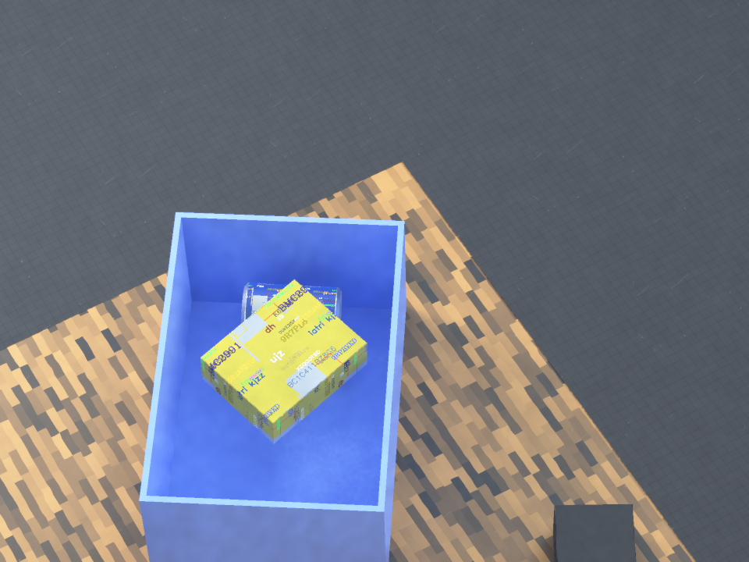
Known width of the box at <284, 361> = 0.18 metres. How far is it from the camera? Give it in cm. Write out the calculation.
Actual size = 18.0 cm (your figure)
Edge pixels: (231, 405), (336, 315)
Size in pixels = sqrt((336 - 231)^2 + (405 - 315)^2) = 138 px
Focal length: about 2890 px
Distance from the camera = focal length * actual size / size in pixels = 2890 * 18.0 / 138 = 377.0 cm
